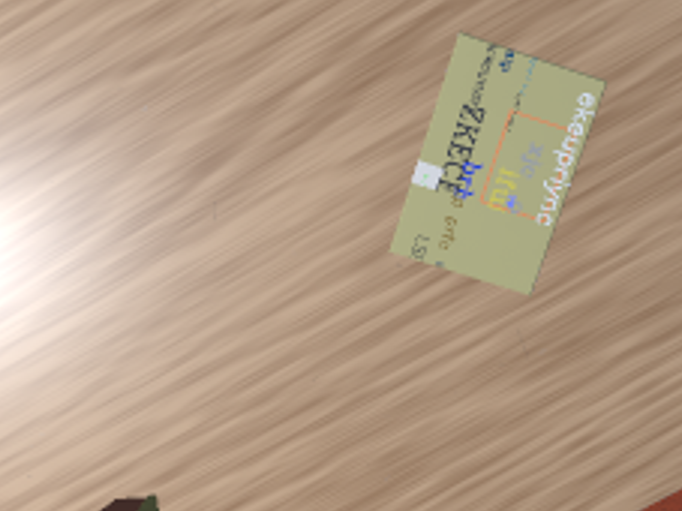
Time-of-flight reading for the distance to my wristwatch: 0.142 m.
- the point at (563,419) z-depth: 0.396 m.
